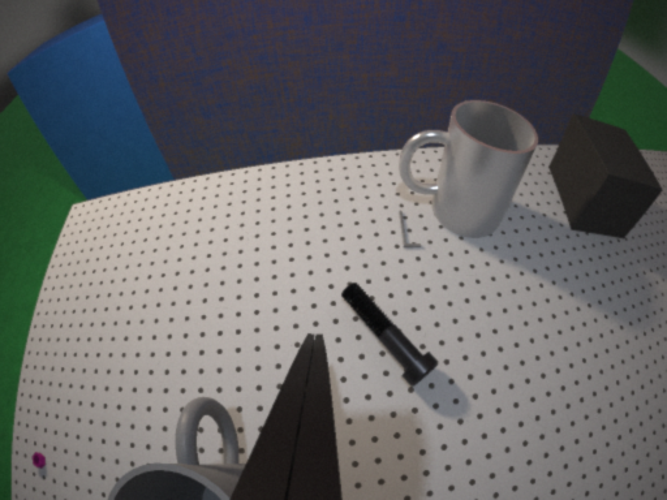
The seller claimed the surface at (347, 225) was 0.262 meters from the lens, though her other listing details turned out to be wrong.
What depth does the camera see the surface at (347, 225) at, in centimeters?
The surface at (347, 225) sits 29.5 centimetres from the camera.

